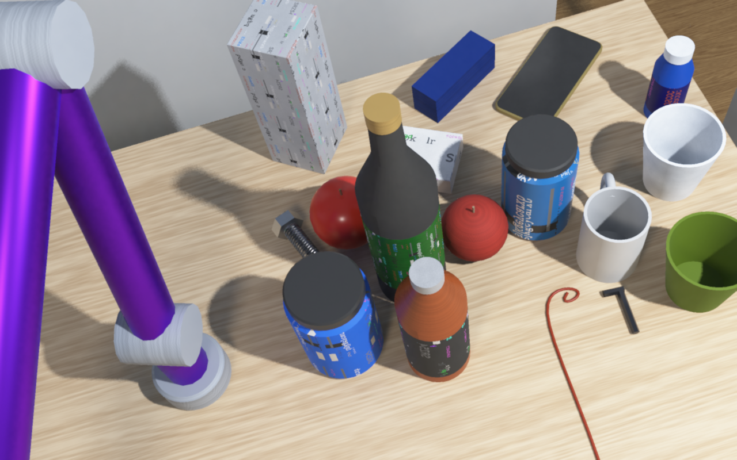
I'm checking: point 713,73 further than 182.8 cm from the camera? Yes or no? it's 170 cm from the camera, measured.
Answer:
No.
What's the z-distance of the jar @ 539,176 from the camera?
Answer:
73.8 cm.
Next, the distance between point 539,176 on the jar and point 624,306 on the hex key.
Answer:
15.7 cm.
